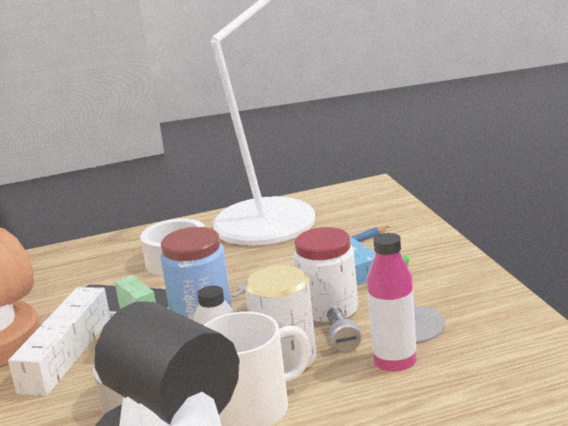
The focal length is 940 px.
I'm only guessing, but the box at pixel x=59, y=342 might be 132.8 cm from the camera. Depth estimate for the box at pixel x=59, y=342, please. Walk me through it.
Physical size ≈ 5.9 cm
Endpoints: (42, 325), (78, 357)
Size in the image = √((78 - 42)² + (357 - 325)²) = 48 px
Distance = focal length × physical size / size in the image = 940 × 5.9 / 48 = 115.5 cm
